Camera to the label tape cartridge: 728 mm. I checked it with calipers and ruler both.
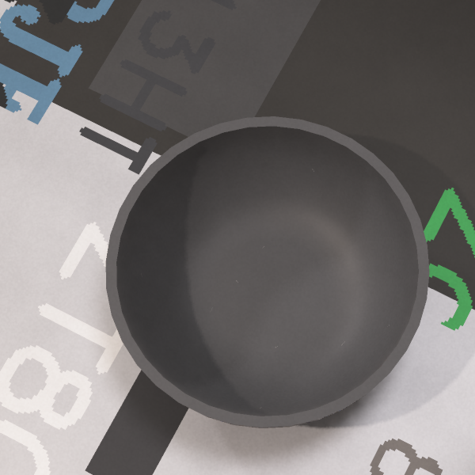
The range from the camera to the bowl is 442 mm.
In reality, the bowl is 90 mm wide.
